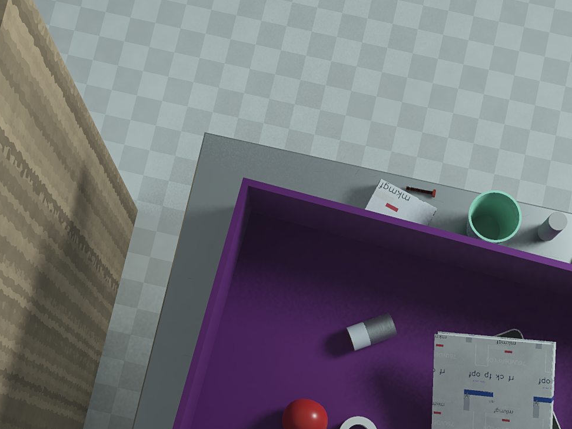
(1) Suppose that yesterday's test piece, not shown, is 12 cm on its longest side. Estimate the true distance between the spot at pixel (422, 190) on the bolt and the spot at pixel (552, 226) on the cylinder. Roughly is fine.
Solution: 19 cm
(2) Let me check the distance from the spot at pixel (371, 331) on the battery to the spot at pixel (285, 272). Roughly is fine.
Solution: 15 cm
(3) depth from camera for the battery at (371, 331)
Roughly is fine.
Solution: 189 cm
